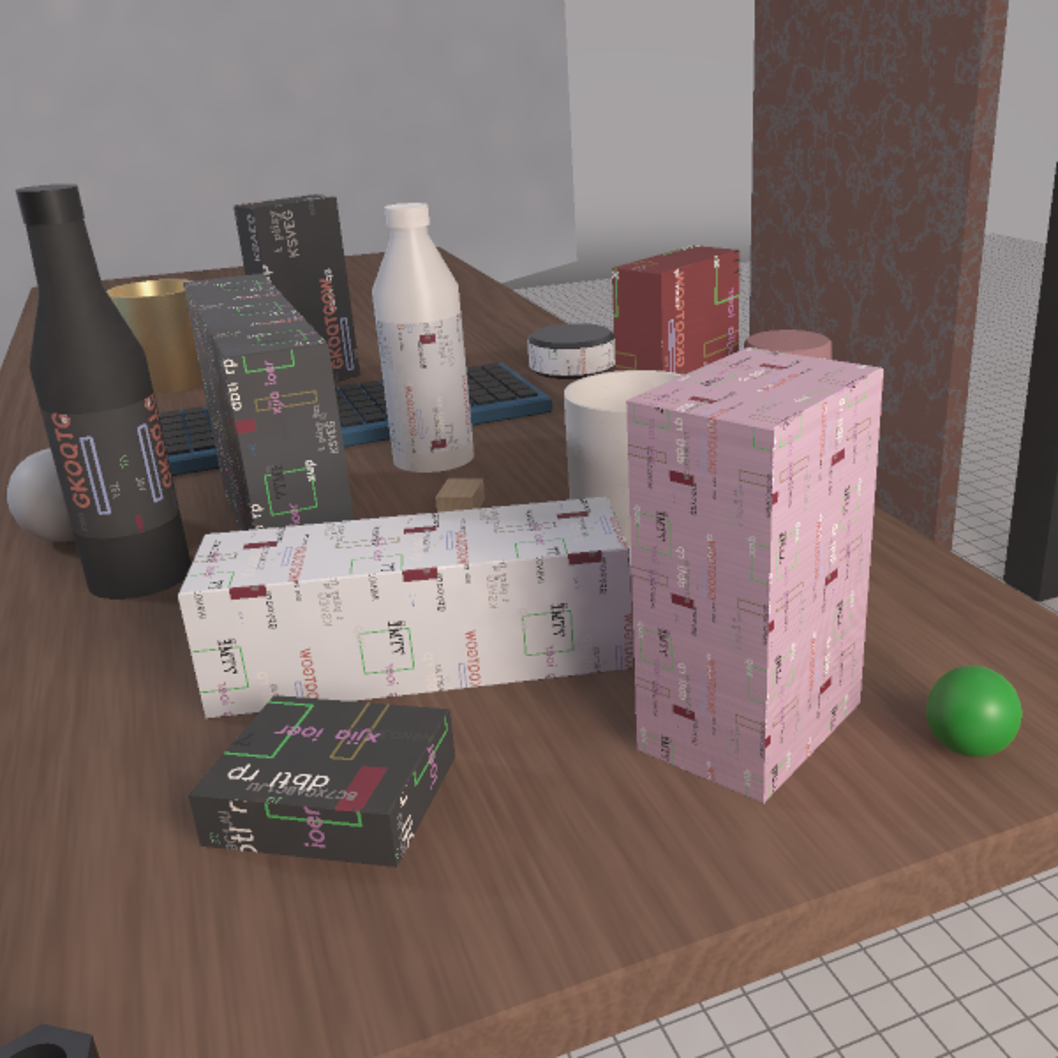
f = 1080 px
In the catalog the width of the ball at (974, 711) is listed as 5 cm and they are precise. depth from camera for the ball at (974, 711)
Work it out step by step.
True size ≈ 5.0 cm (as stated)
Endpoints: (940, 678), (1008, 745)
Size in pixels = √((1008 - 940)² + (745 - 678)²) = 95 px
Distance from the camera = focal length × true size / size in pixels = 1080 × 5.0 / 95 = 56.8 cm
